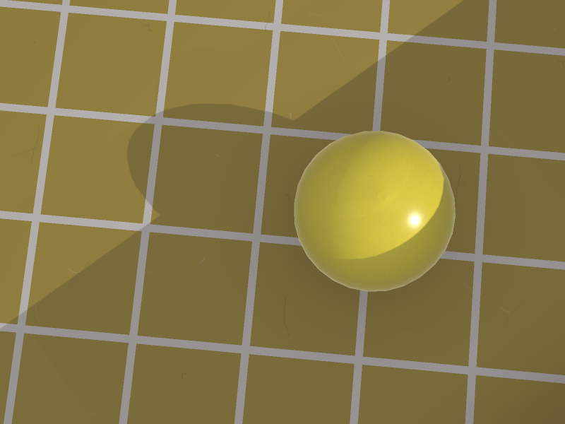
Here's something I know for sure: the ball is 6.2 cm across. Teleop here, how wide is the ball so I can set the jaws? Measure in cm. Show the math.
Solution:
Actual size = 6.2 cm (from the question)
So the width is 6.2 cm.
